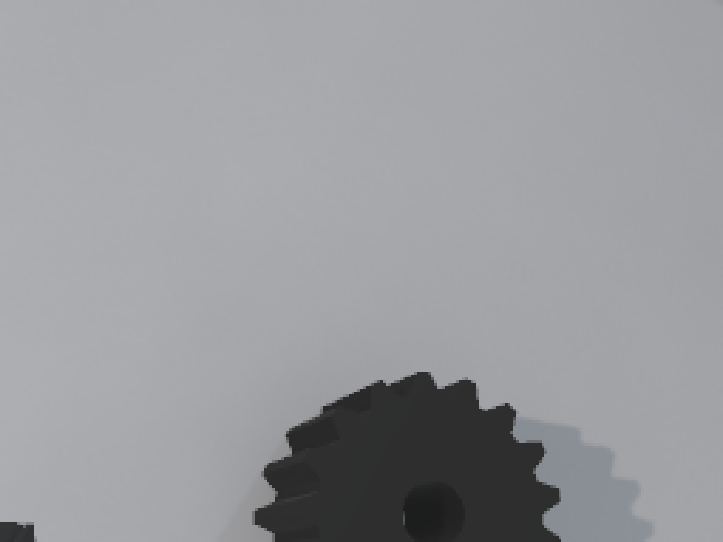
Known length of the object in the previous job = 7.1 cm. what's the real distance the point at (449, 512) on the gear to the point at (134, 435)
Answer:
5 cm
